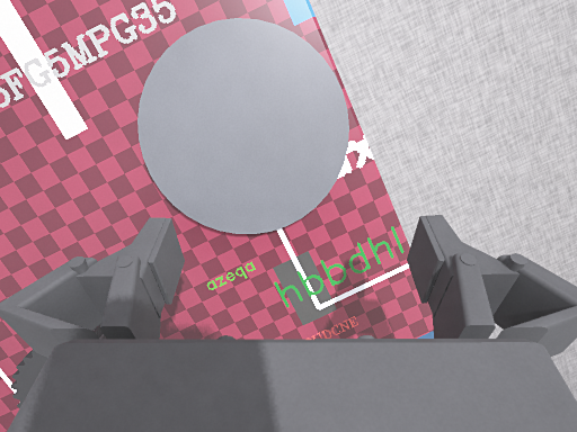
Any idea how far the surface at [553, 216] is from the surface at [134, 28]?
Approx. 1454 millimeters.
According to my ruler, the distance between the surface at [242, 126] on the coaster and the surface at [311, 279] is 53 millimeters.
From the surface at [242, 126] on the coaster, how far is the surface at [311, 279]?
53 millimeters.
